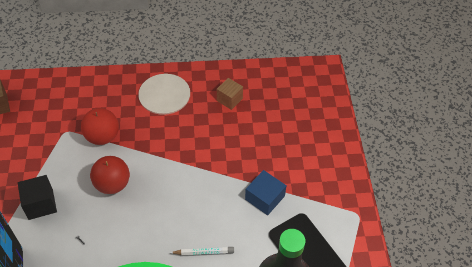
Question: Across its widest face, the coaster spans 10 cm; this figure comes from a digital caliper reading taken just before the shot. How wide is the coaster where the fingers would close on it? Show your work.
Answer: True span: about 10.0 cm (your figure)
No estimate is needed, so the answer is 10.0 cm.
